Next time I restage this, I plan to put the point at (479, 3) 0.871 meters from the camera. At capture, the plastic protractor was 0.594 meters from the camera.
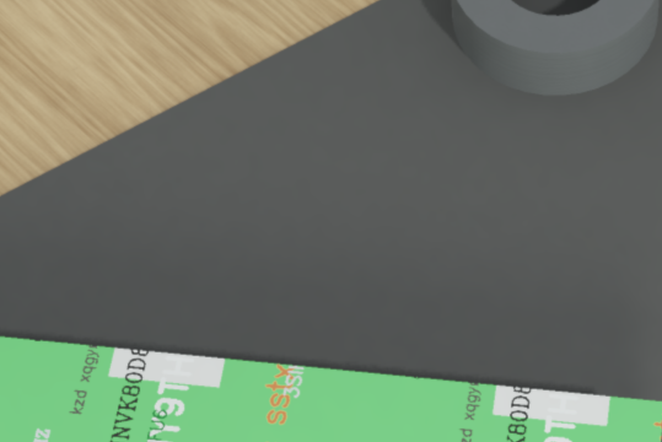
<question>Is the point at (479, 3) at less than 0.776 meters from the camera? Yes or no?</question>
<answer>Yes</answer>
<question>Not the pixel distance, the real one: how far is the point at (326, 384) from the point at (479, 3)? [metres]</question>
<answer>Straight line: 0.128 meters.</answer>
